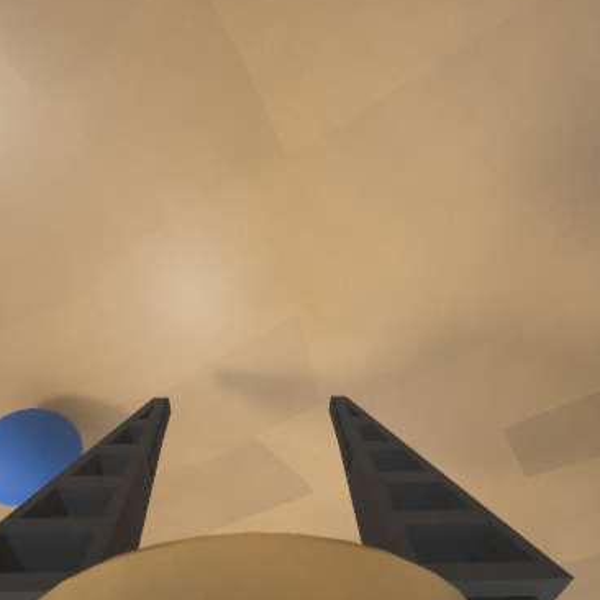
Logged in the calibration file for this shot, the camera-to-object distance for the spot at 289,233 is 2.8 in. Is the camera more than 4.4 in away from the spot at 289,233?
Nope
